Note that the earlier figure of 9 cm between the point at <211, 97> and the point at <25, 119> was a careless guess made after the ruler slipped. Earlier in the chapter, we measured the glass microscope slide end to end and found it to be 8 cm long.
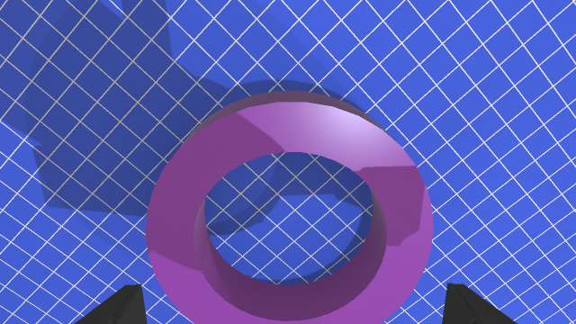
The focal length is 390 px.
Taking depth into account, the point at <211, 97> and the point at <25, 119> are 8 cm apart.
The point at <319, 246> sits 18 cm from the camera.
